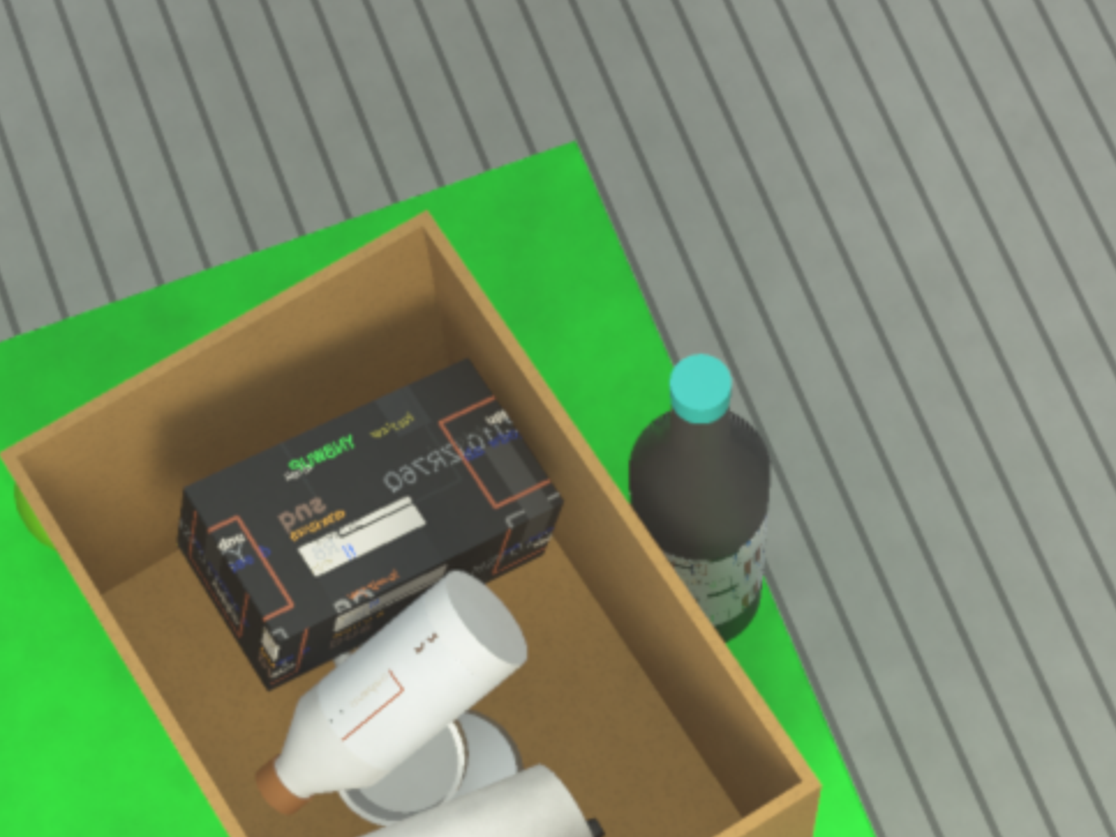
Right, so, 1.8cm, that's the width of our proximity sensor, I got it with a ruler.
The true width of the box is 11cm.
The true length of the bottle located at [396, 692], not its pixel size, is 16cm.
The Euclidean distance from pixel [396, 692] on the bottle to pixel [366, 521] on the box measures 11cm.
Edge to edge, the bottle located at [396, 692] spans 6cm.
